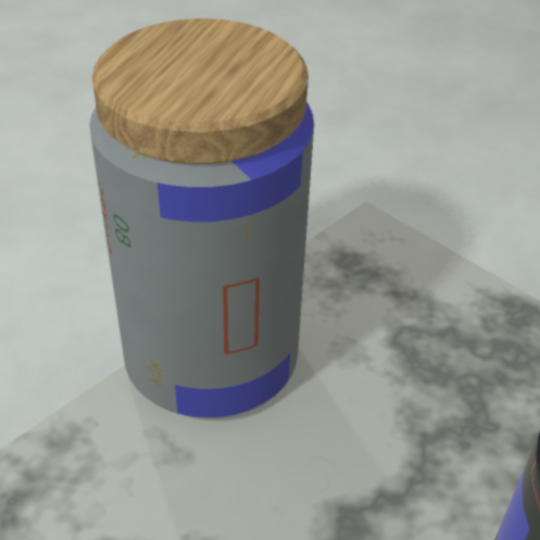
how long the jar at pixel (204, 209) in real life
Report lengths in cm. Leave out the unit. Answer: 15.3
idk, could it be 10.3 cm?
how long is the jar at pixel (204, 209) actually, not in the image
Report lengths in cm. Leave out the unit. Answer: 15.3
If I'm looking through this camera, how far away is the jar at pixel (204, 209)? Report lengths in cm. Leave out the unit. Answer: 26.9
